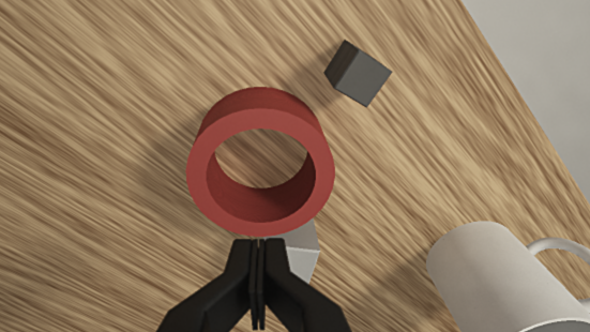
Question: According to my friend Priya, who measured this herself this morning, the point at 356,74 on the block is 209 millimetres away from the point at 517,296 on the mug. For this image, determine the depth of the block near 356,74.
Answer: It's 214 millimetres away.

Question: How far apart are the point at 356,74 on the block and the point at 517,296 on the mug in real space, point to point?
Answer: I'll go with the given 209 millimetres.

